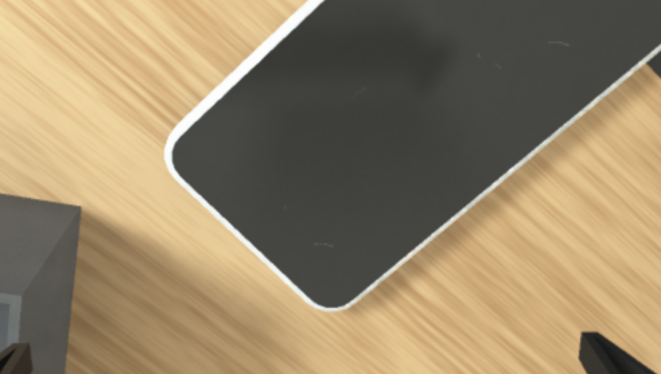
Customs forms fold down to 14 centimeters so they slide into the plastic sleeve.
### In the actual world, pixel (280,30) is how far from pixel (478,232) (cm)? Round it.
8

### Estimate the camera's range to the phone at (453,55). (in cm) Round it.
21

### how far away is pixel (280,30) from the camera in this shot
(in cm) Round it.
21

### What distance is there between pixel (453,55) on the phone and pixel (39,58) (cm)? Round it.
11

